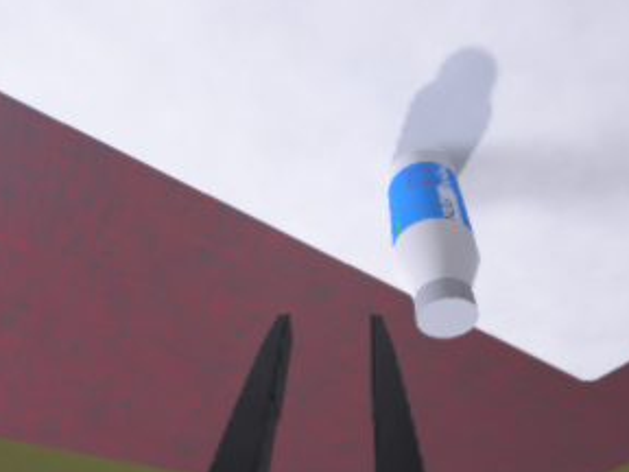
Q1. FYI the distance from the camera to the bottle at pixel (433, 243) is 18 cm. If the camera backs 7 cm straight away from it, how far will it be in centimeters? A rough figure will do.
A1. 25 cm

